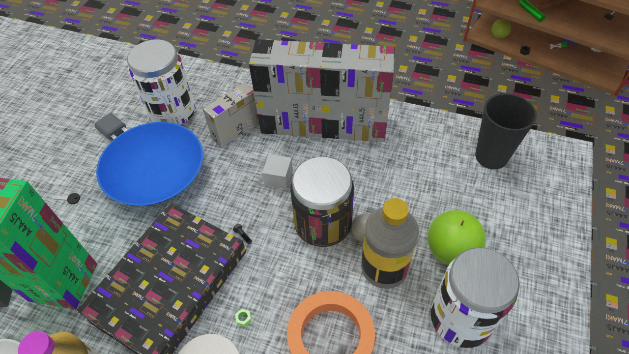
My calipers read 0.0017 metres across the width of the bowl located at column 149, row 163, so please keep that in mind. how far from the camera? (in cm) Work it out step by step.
0.0017 metres can't be right, so I'll go by the picture.
Physical size ≈ 16.6 cm
Edge pixels: (98, 181), (201, 146)
Size in the image = √((201 − 98)² + (181 − 146)²) = 109 px
Focal length ≈ 500 px
Distance from the camera = focal length × physical size ÷ size in the image = 500 × 16.6 ÷ 109 = 76.1 cm
